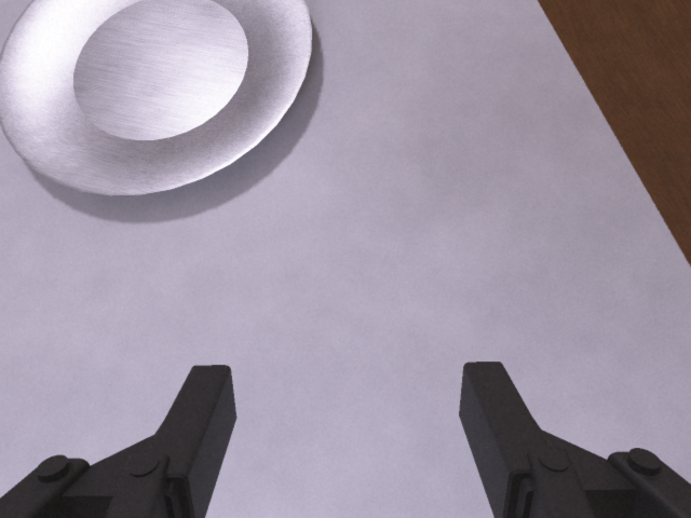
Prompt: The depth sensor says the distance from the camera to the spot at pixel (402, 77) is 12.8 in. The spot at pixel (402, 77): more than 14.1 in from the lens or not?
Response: No.

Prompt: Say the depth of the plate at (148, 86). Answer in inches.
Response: 13.2 in.

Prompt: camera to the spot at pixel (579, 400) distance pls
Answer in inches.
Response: 9.8 in.

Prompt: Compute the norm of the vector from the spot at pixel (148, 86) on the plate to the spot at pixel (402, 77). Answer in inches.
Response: 7.2 in.

